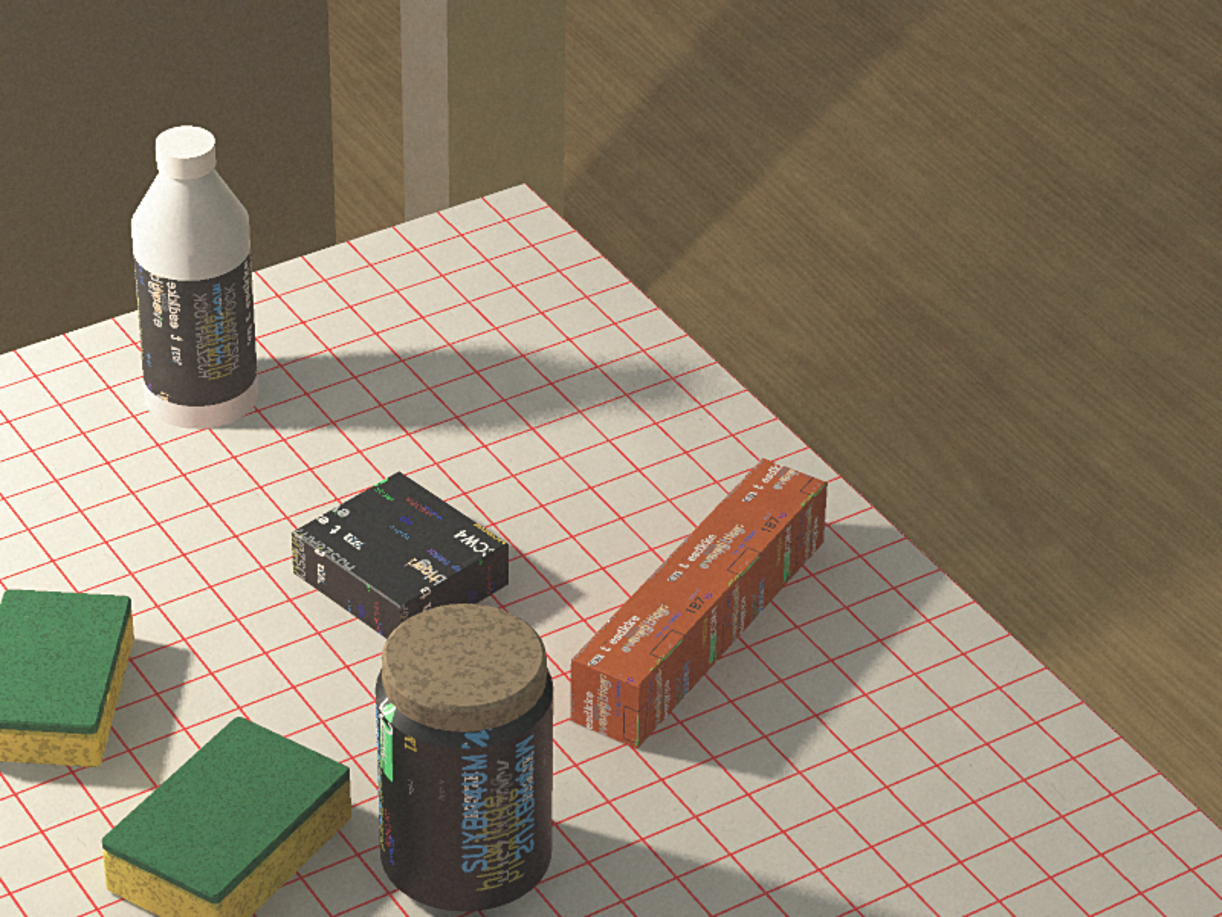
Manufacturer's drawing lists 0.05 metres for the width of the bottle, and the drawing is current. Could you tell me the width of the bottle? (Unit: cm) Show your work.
True span ≈ 5.0 cm (your figure)
Answer: 5.0 cm
